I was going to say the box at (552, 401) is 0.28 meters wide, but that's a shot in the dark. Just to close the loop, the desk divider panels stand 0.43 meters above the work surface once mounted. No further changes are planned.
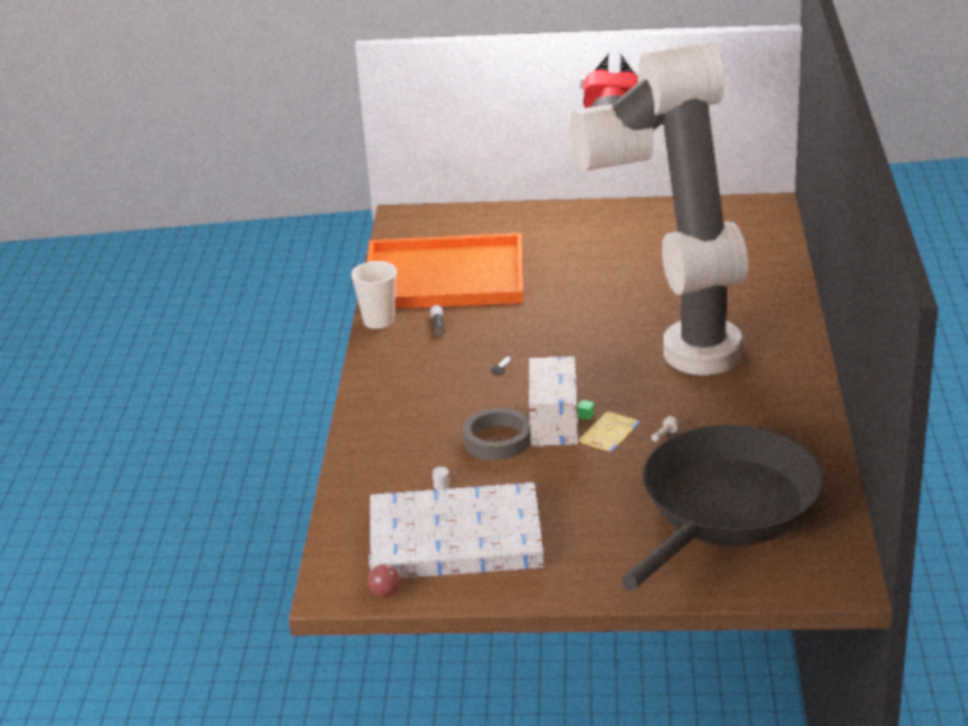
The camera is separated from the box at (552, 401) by 2.46 meters.
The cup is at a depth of 2.76 meters.
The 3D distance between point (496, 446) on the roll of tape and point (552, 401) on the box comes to 0.1 meters.
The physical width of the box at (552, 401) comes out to 0.06 meters.
